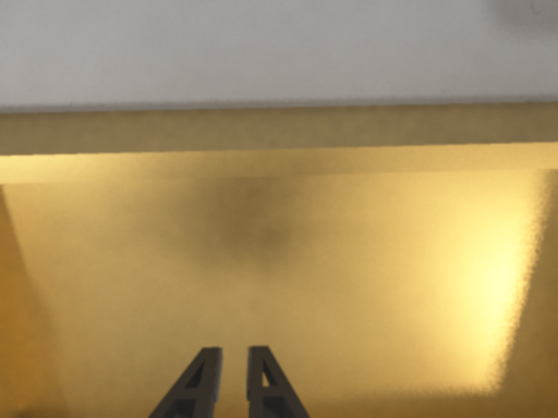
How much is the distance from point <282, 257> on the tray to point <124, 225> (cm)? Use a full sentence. A string stretched from point <282, 257> on the tray to point <124, 225> would measure 5.1 cm.
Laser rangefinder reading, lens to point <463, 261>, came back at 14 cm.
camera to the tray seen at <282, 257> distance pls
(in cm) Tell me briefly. The depth of the tray seen at <282, 257> is 13.6 cm.
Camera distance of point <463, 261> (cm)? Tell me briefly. The camera is separated from point <463, 261> by 14 cm.
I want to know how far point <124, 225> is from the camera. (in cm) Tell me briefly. The camera is separated from point <124, 225> by 12.9 cm.
